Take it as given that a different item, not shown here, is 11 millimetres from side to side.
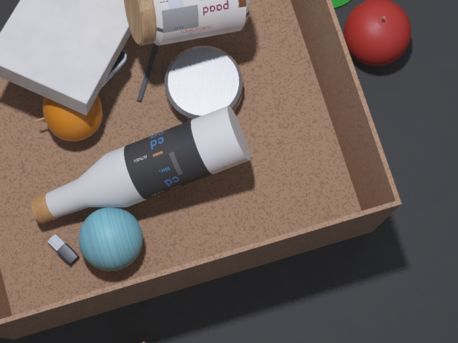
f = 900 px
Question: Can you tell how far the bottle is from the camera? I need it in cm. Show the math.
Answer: True size ≈ 5.8 cm
Endpoints: (127, 145), (148, 198)
Apparent size = √((148 − 127)² + (198 − 145)²) = 57 px
Depth = focal length × true size / apparent size = 900 × 5.8 / 57 = 91.6 cm
